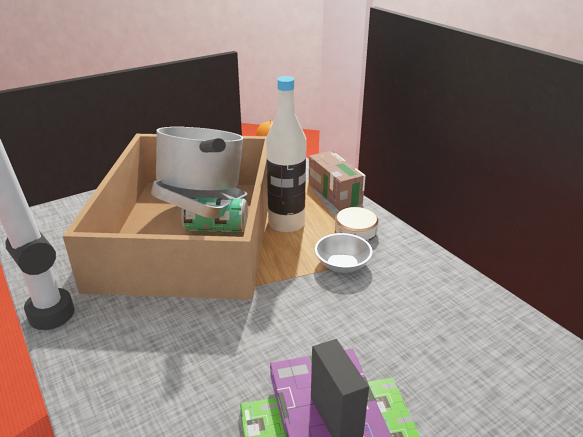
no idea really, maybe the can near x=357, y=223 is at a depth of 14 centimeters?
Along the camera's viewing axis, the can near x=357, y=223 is 104 centimeters out.
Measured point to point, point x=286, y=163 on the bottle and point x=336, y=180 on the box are 17 centimeters apart.
